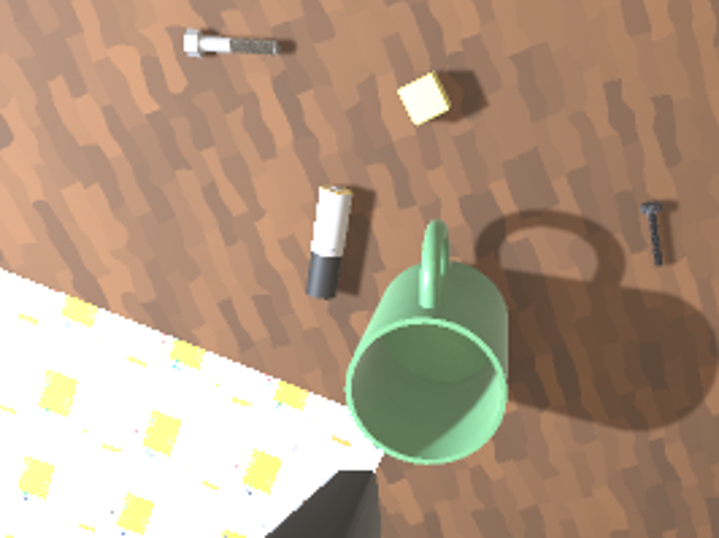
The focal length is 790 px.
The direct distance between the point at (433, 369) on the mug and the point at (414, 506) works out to 10.7 centimetres.
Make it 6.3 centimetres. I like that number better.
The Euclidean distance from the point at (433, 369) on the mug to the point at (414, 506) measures 10.7 centimetres.
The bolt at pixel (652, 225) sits 44.2 centimetres from the camera.
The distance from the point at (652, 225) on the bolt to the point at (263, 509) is 32.5 centimetres.
